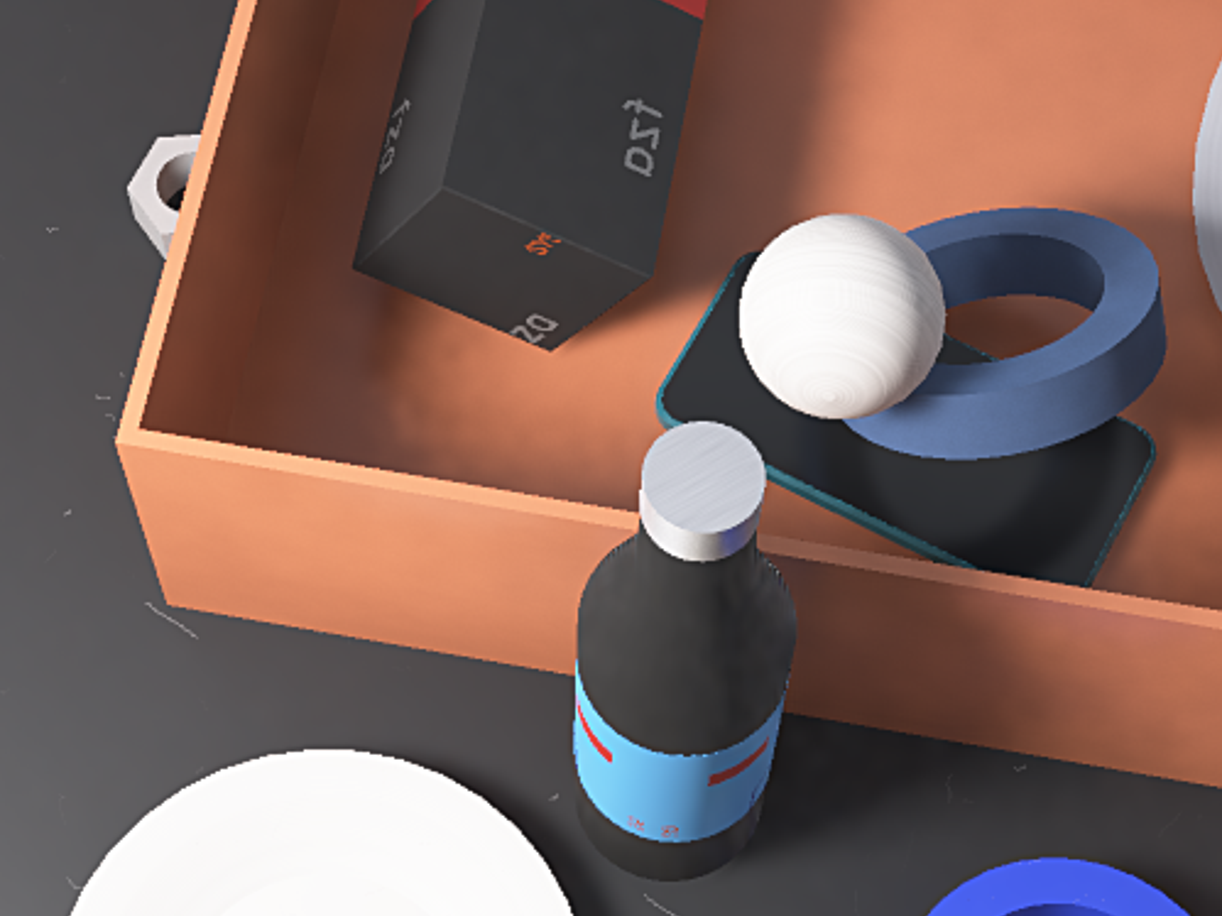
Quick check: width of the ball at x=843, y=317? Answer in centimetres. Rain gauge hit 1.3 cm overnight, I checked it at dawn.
6 cm.

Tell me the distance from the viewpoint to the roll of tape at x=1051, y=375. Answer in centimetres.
85.2 cm.

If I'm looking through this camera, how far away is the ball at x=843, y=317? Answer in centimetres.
82 cm.

